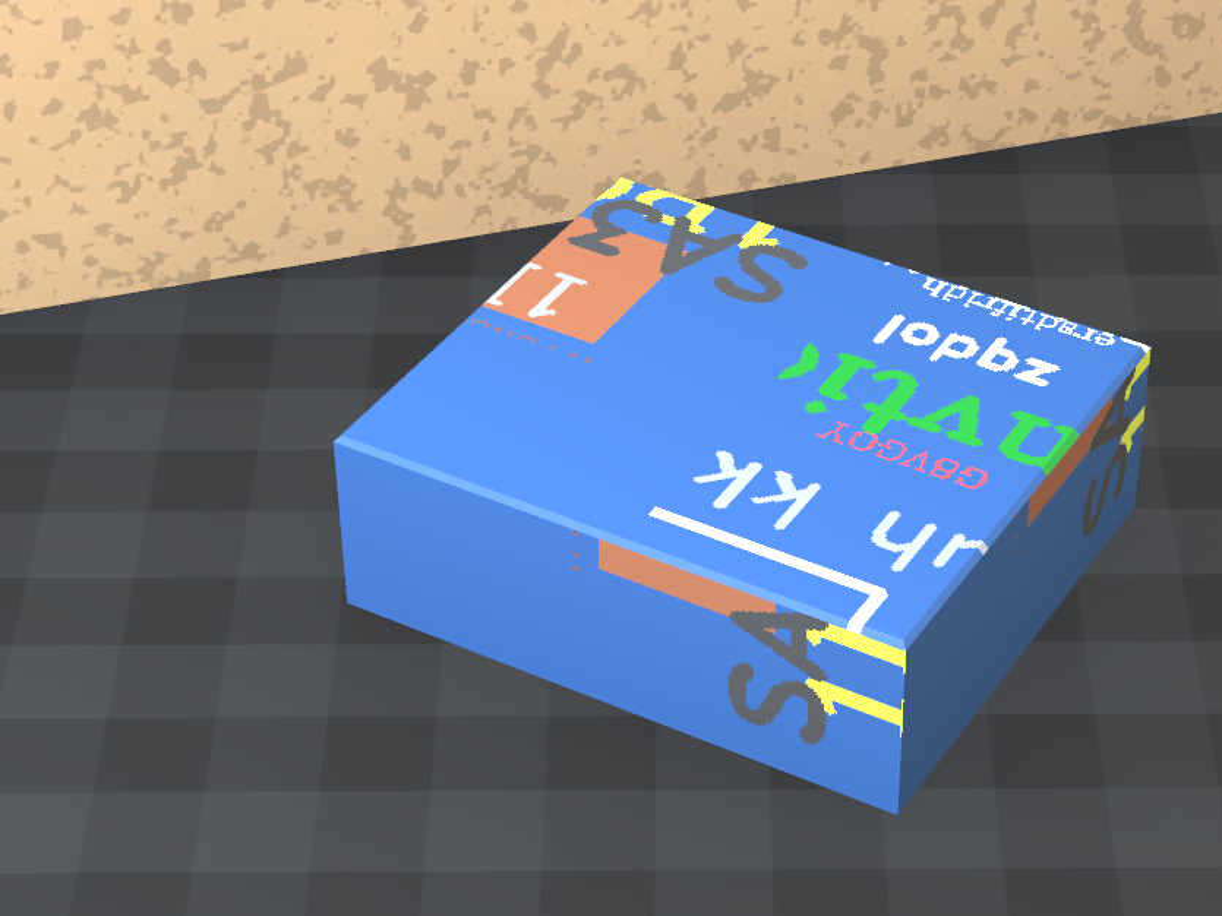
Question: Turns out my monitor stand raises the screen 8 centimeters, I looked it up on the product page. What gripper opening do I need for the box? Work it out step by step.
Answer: Distance from the camera: about 45.8 cm
Opposite edges: (431, 352), (1064, 596)
Apparent size = sqrt((1064 - 431)^2 + (596 - 352)^2) = 678 px
Focal length: about 3450 px
Real size = distance from the camera * apparent size / focal length = 45.8 * 678 / 3450 = 9.0 cm
